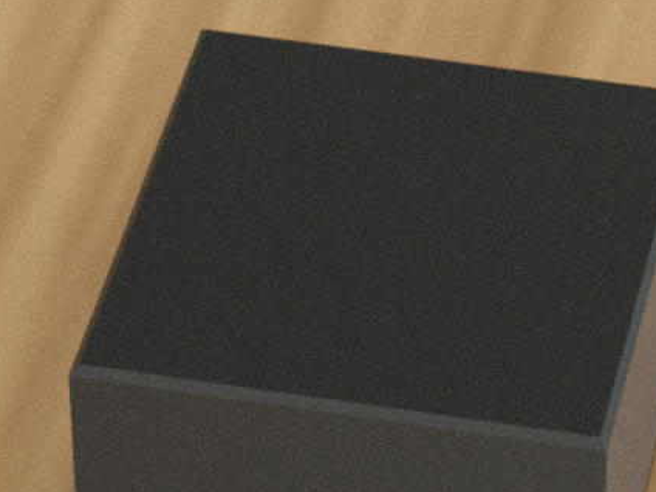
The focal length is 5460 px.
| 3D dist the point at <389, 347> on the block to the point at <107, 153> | 7.2 centimeters |
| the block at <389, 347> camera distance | 47.7 centimeters |
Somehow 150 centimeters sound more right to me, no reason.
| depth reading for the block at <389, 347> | 47.7 centimeters |
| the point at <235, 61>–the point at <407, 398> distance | 4.9 centimeters |
